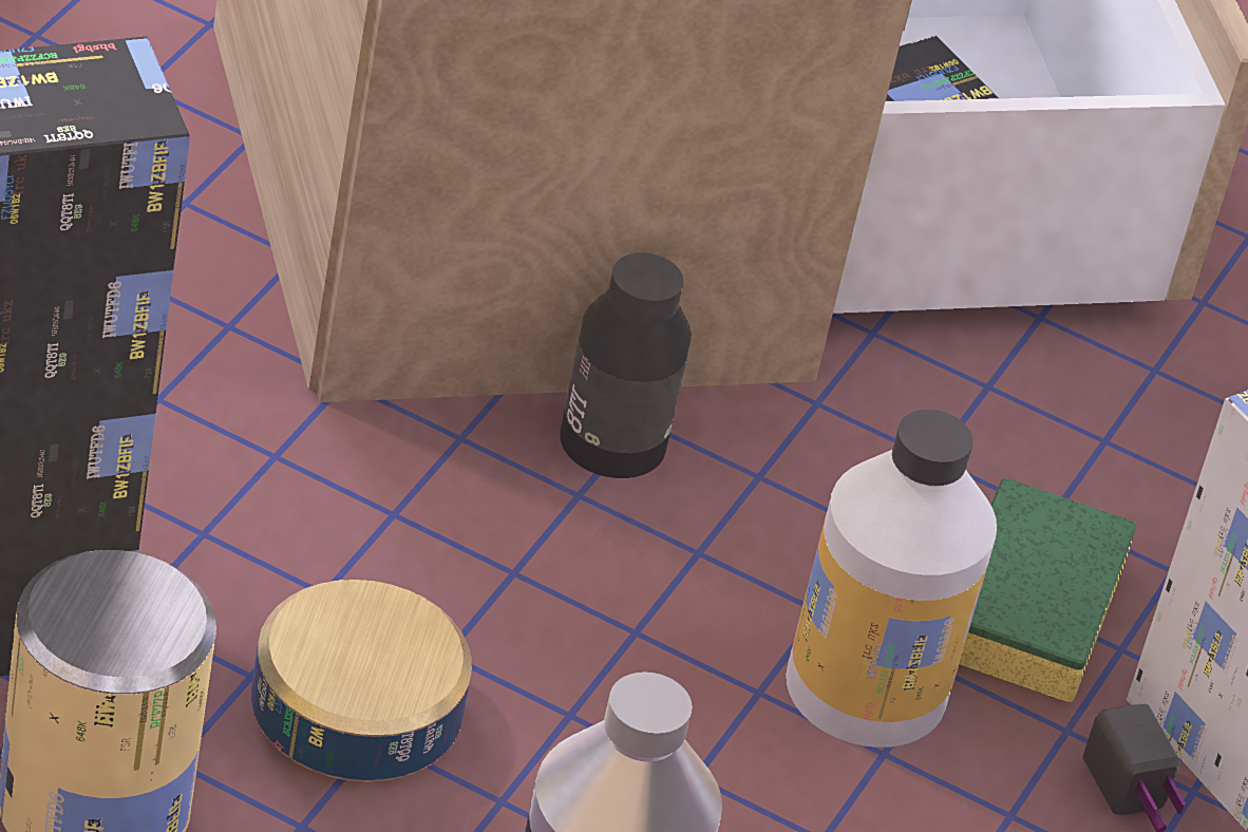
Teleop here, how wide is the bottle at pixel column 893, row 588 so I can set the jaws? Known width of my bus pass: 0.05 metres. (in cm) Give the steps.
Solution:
Depth ≈ 190.7 cm
Opposite edges: (816, 555), (977, 599)
Span in the image = sqrt((977 - 816)^2 + (599 - 555)^2) = 167 px
Focal length ≈ 4790 px
Actual span = depth * span in the image / focal length = 190.7 * 167 / 4790 = 6.6 cm
